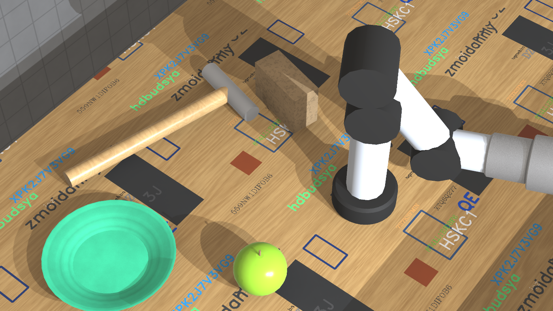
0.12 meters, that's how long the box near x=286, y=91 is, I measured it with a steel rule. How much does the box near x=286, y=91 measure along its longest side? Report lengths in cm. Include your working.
Actual size: about 12.0 cm (given)
No estimate is needed, so the answer is 12.0 cm.
